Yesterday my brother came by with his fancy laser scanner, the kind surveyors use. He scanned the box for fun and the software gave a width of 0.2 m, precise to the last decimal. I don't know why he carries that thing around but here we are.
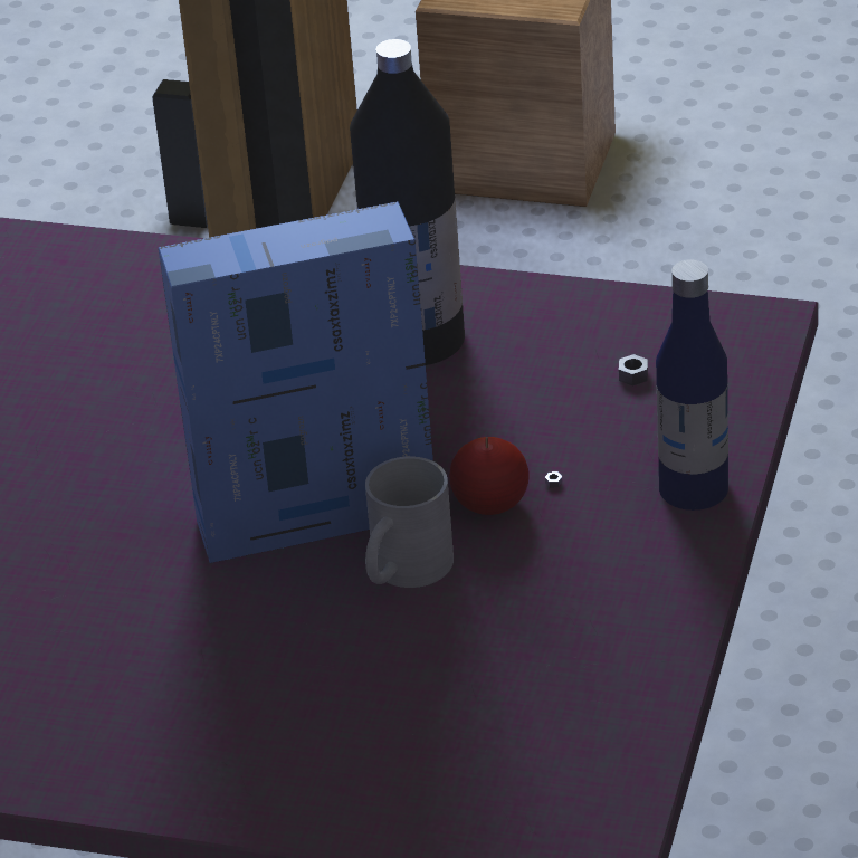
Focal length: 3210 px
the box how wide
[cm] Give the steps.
True size ≈ 20.0 cm (from the question)
So the width is 20.0 cm.
